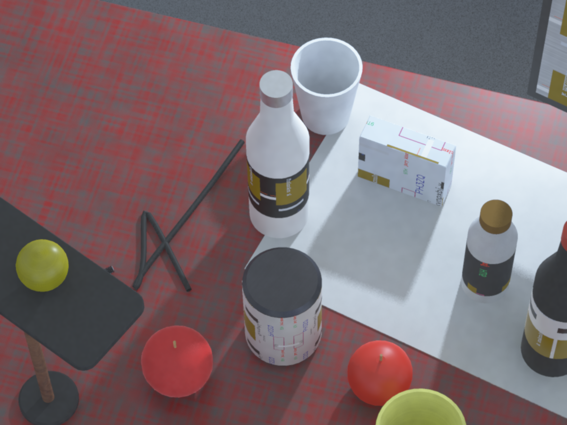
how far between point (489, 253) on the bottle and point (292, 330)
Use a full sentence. Point (489, 253) on the bottle and point (292, 330) are 0.2 m apart.
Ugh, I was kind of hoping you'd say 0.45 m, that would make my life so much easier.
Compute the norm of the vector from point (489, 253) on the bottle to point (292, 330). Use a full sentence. The vector from point (489, 253) on the bottle to point (292, 330) has a length of 0.2 m.
